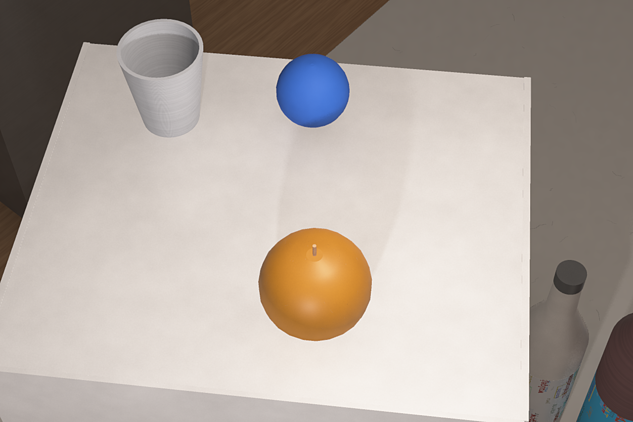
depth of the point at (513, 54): 66.5 inches.
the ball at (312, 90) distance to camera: 33.2 inches.
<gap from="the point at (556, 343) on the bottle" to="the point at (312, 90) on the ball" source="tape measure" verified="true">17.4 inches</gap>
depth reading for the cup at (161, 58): 33.8 inches.
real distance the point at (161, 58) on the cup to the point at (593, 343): 28.6 inches.
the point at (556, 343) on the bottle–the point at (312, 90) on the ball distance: 17.4 inches.
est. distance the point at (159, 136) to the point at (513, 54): 35.6 inches.
